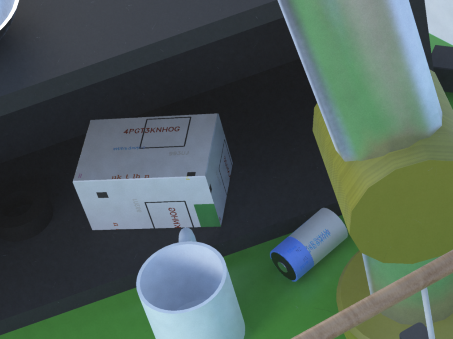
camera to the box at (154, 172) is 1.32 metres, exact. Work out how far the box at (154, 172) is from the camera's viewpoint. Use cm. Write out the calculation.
Depth ≈ 132.0 cm (from the question)
So the depth is 132.0 cm.
